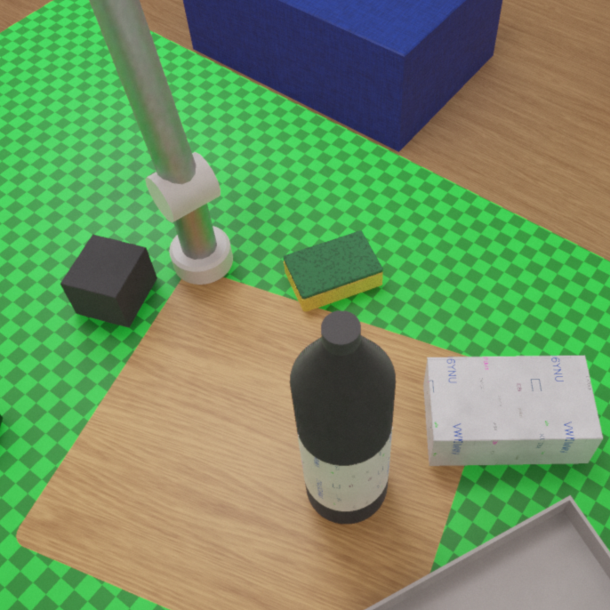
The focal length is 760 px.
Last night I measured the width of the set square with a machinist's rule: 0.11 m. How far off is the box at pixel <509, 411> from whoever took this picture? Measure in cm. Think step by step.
Actual span ~ 11.4 cm
Endpoints: (512, 357), (513, 463)
Apparent span = sqrt((513 - 512)**2 + (463 - 357)**2) = 106 px
Distance from the camera = focal length * actual span / apparent span = 760 * 11.4 / 106 = 81.7 cm
